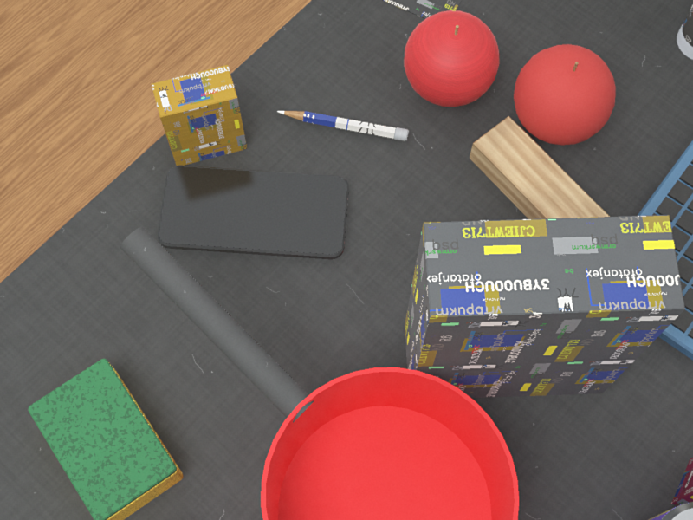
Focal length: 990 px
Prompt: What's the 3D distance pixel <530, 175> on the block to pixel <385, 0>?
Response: 226 millimetres

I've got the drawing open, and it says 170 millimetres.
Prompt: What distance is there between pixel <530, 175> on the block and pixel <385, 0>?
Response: 170 millimetres

